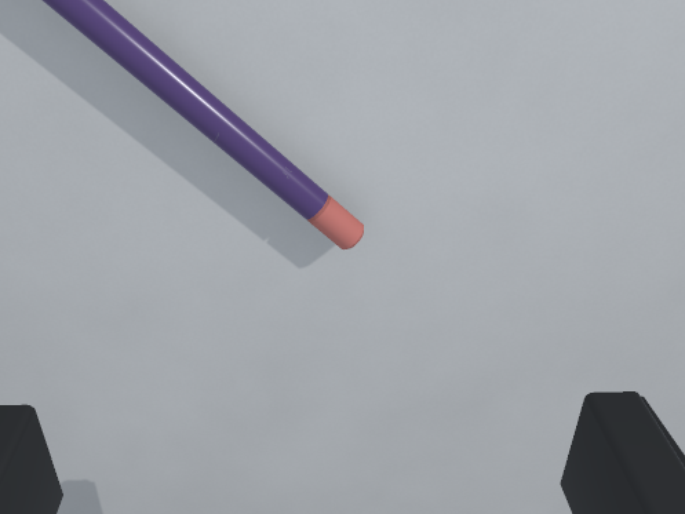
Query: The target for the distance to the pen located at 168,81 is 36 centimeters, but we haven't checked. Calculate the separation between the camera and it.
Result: I'd estimate 14.5 centimeters.
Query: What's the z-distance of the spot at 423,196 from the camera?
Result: About 17.3 centimeters from the camera.
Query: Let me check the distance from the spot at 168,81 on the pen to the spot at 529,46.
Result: They're about 8.2 centimeters apart.
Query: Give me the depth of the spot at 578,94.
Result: Around 16 centimeters.
